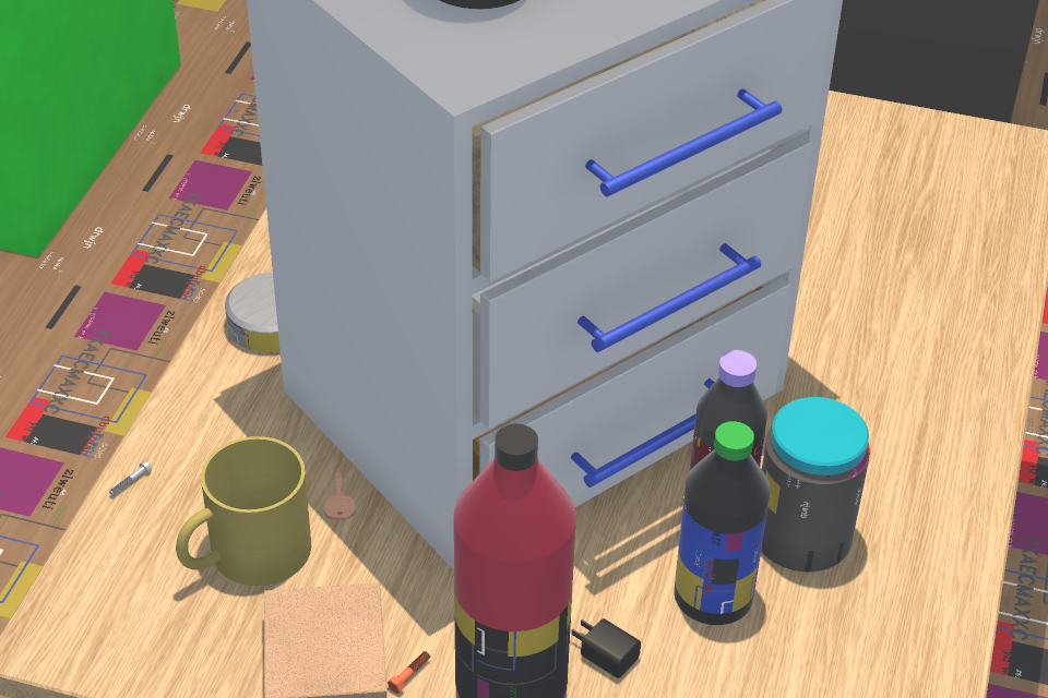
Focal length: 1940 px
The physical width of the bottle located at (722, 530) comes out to 0.07 metres.
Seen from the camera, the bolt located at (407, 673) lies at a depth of 1.56 metres.
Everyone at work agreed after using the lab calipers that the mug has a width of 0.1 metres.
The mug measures 0.1 metres across.
